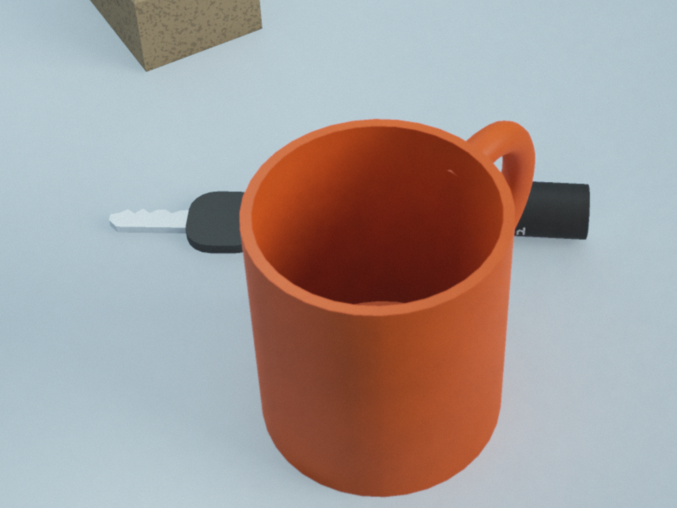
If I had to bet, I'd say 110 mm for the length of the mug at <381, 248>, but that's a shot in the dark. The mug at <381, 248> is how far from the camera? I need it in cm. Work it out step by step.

Actual span ≈ 10.3 cm
Edge pixels: (383, 496), (388, 120)
Apparent span = √((388 − 383)² + (496 − 120)²) = 376 px
Focal length ≈ 1350 px
Distance from the camera = focal length × actual span / apparent span = 1350 × 10.3 / 376 = 37.0 cm
